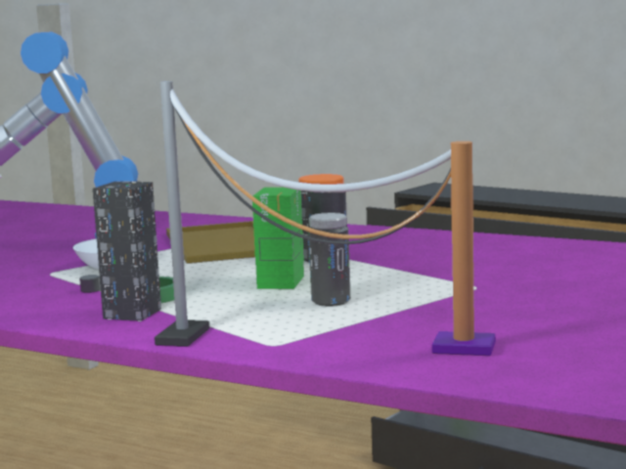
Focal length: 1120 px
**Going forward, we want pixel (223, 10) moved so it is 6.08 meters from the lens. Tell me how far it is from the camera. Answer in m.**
about 4.58 meters

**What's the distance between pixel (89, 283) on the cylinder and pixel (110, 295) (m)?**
about 0.19 meters

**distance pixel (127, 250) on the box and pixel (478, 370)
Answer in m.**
about 0.58 meters

